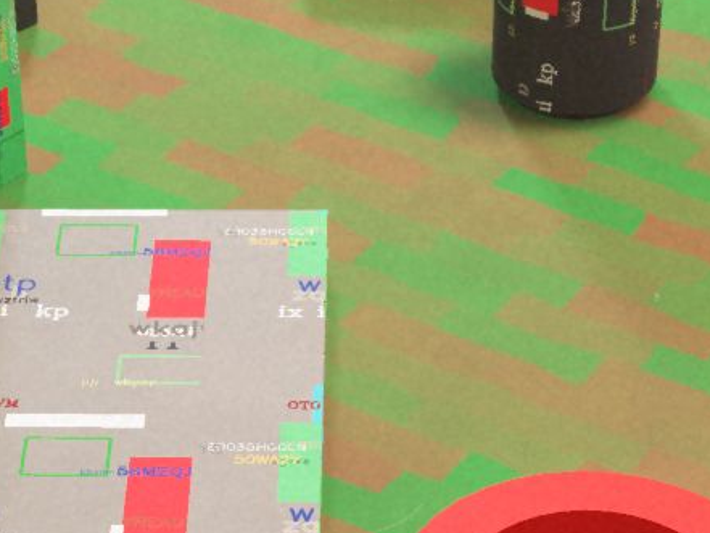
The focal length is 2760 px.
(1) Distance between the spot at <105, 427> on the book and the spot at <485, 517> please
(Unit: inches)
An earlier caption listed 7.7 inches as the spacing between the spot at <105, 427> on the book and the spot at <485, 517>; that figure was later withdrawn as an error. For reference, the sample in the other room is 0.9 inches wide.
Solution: about 5.7 inches
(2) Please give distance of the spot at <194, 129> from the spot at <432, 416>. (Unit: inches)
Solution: about 7.7 inches
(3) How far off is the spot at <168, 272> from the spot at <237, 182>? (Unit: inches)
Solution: about 3.4 inches
